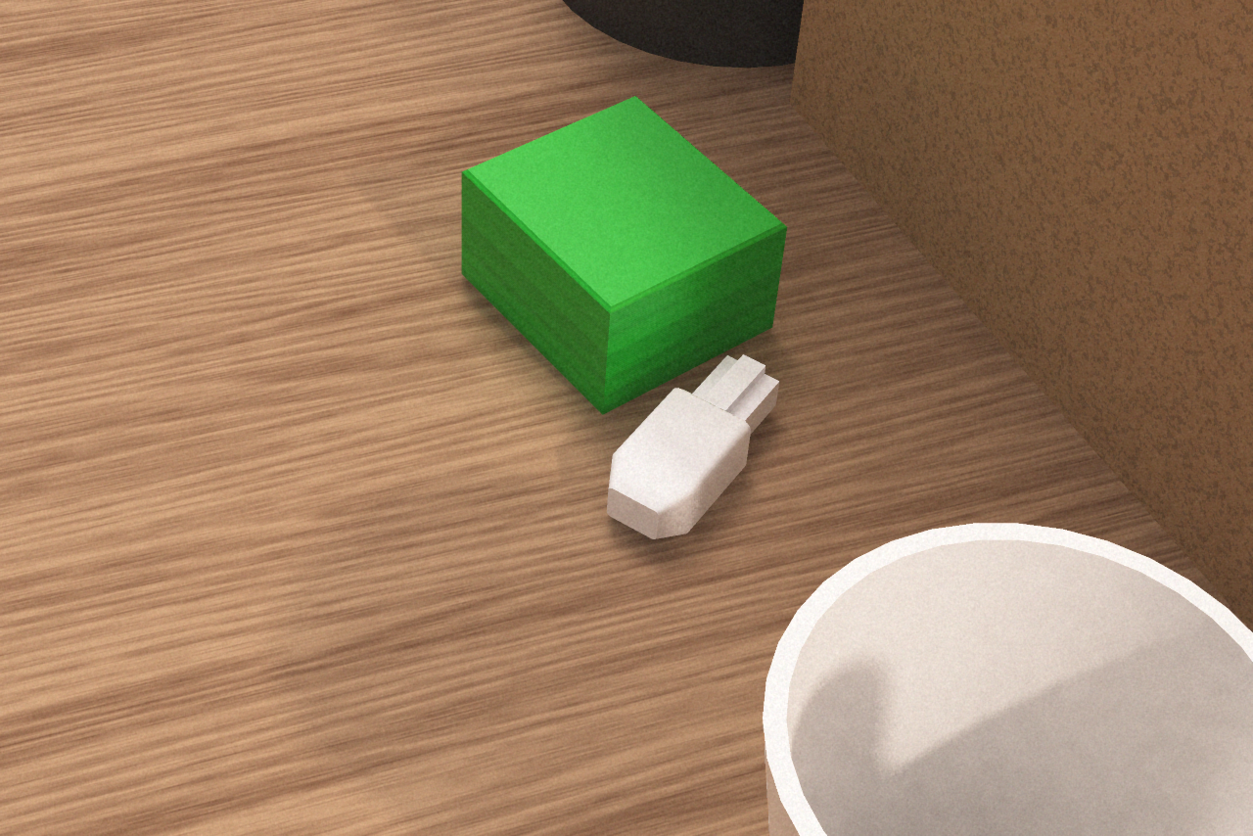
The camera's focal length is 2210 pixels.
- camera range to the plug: 40cm
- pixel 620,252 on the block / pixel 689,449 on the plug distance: 4cm
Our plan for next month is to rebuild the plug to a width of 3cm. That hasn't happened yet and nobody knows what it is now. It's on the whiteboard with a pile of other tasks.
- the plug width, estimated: 2cm
